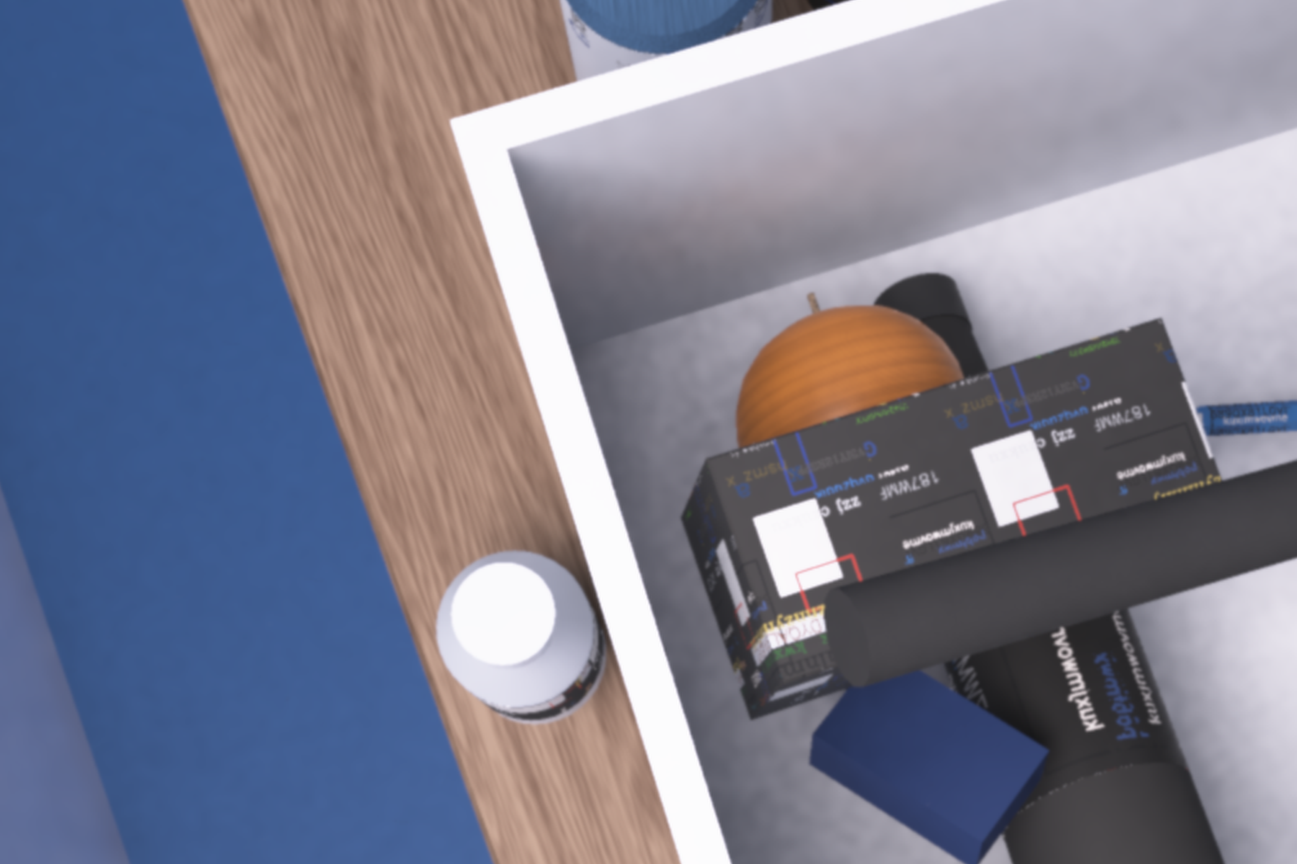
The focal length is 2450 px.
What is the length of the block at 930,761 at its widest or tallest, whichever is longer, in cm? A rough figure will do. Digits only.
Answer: 6
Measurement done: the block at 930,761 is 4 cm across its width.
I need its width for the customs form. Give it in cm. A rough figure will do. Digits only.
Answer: 4
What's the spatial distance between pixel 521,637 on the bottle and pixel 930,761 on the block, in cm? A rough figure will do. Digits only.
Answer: 12
